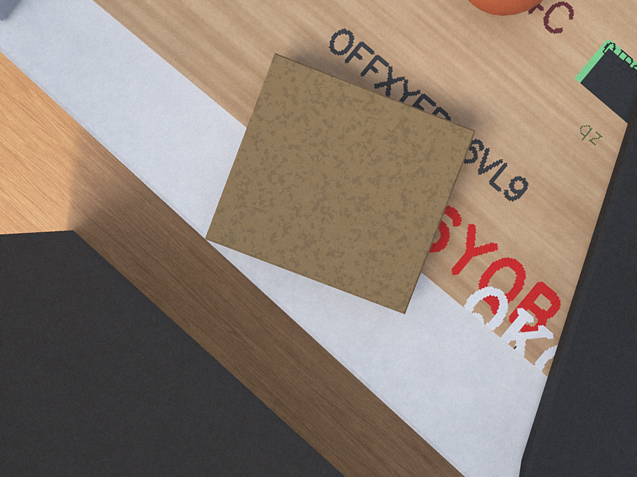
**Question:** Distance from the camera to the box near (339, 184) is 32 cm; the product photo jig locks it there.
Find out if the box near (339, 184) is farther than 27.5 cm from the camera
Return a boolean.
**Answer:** true

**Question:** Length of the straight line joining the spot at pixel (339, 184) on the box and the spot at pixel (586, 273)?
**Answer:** about 14.2 cm

